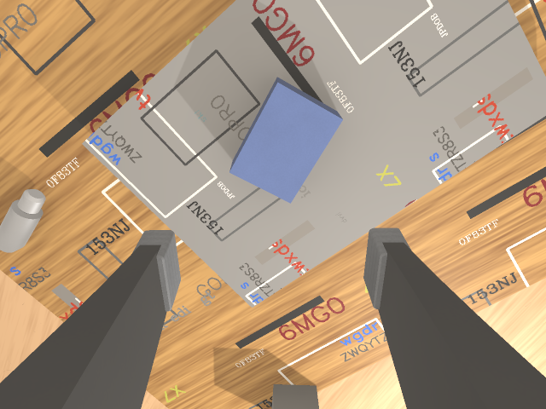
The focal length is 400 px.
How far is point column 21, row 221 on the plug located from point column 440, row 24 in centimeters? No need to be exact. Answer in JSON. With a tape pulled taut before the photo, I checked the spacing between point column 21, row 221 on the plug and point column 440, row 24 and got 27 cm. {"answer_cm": 27}
